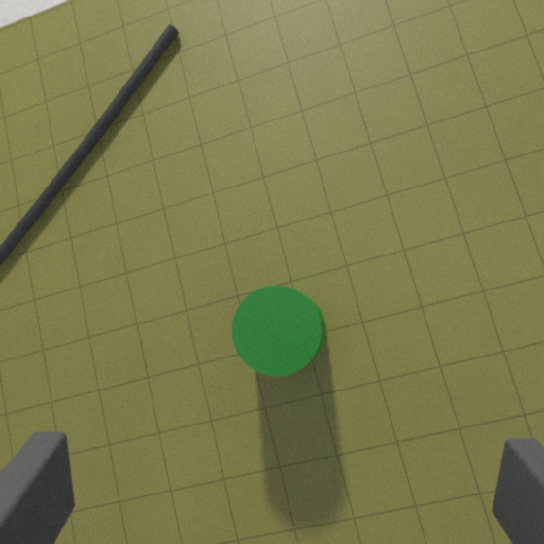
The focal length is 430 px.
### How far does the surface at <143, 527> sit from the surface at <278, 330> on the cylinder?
That's roughly 12.7 centimeters.

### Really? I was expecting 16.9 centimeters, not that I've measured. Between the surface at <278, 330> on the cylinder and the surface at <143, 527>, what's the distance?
Around 12.7 centimeters, point to point.

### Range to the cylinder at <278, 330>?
Estimated at 17.2 centimeters.

